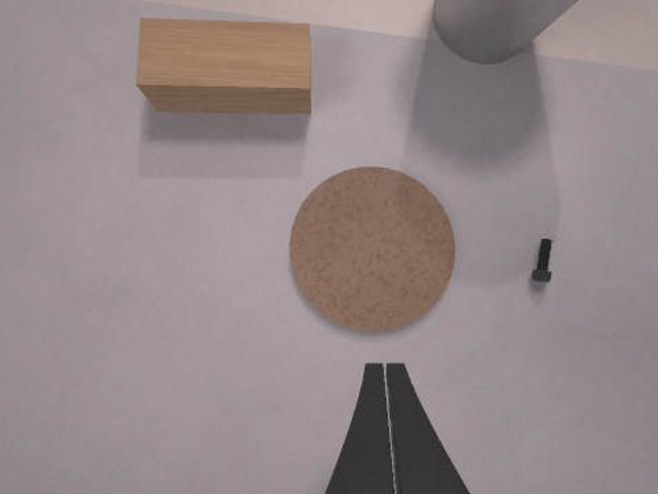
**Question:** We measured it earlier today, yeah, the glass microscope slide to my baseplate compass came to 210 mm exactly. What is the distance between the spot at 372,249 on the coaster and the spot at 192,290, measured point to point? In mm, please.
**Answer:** 95

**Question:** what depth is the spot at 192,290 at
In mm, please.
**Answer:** 217

